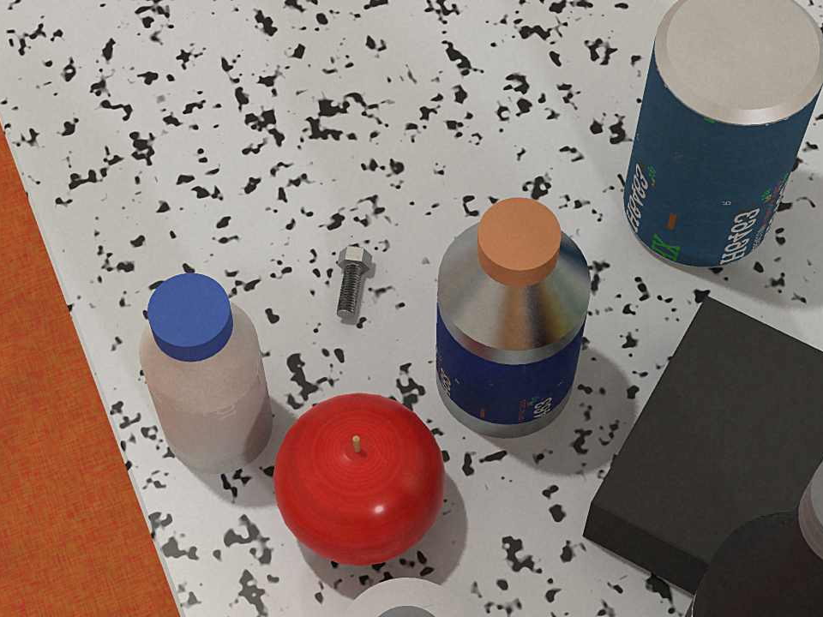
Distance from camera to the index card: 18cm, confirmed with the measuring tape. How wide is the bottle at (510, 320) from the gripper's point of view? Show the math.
Depth: about 65.5 cm
Endpoints: (437, 311), (584, 323)
Span in the image = sqrt((584 - 437)^2 + (323 - 311)^2) = 147 px
Focal length: about 1740 px
Actual span = depth * span in the image / focal length = 65.5 * 147 / 1740 = 5.5 cm
